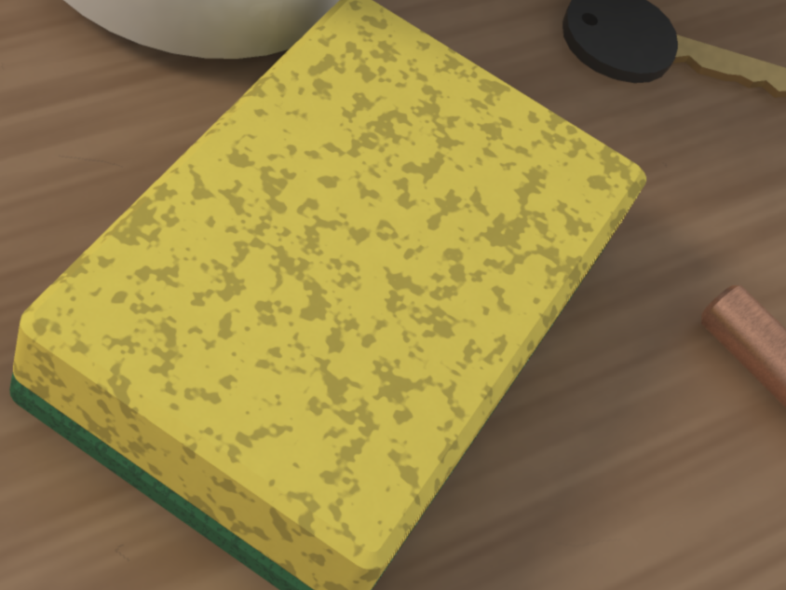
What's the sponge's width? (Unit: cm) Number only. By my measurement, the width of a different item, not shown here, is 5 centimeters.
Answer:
7
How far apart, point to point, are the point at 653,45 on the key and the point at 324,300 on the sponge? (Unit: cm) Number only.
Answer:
13
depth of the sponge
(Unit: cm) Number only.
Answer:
27
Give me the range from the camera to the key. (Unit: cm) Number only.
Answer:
36
